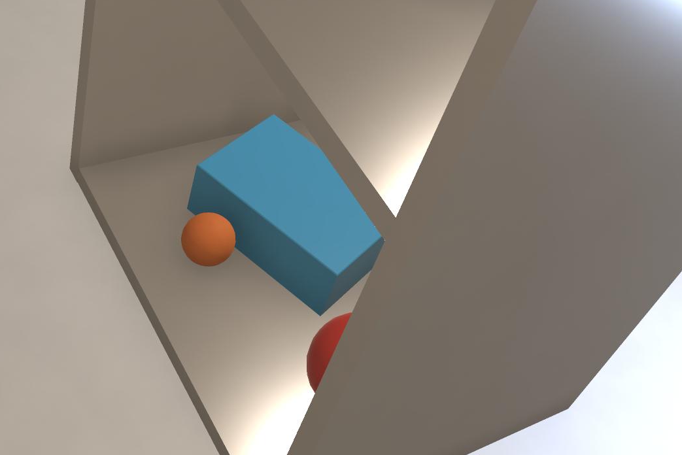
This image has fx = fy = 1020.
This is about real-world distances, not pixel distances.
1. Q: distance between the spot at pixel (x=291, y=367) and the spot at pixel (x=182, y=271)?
Around 11.8 centimeters, point to point.
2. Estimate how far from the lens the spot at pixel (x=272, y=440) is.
72.7 centimeters.
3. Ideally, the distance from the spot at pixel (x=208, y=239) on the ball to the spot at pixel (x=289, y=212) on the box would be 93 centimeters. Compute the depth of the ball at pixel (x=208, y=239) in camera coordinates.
It's about 78.2 centimeters away.
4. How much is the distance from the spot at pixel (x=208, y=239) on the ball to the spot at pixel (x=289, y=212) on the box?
Approximately 6.7 centimeters.
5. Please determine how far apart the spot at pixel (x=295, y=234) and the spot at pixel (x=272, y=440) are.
roughly 15.9 centimeters
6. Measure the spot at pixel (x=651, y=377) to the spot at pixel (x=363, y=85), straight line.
Estimated: 48.9 centimeters.
